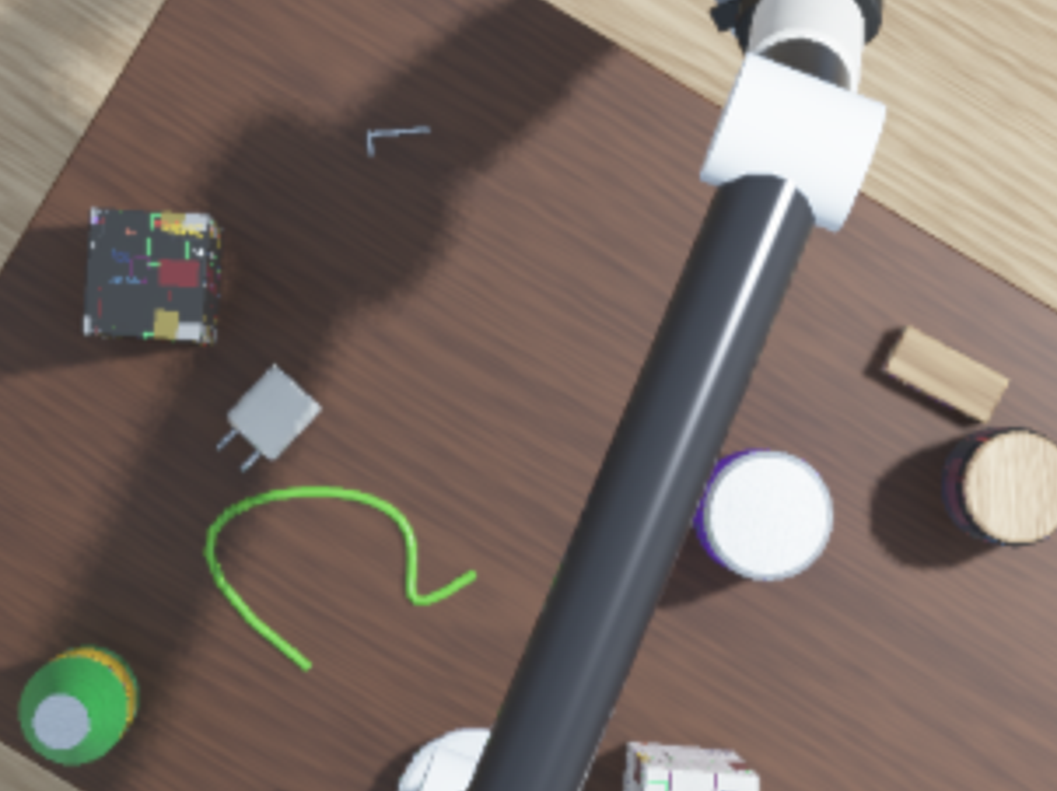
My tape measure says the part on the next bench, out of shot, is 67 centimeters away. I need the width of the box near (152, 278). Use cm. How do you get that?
Distance ≈ 265.4 cm
Edges: (89, 272), (218, 280)
Apparent size = sqrt((218 - 89)^2 + (280 - 272)^2) = 129 px
Focal length ≈ 4840 px
Real size = distance * apparent size / focal length = 265.4 * 129 / 4840 = 7.1 cm
